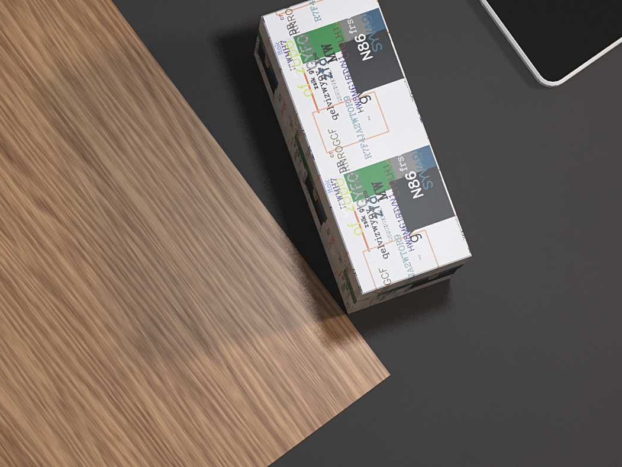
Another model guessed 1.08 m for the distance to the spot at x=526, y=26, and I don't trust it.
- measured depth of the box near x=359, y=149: 1.31 m
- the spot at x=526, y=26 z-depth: 1.42 m
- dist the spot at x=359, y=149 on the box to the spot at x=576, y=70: 0.18 m
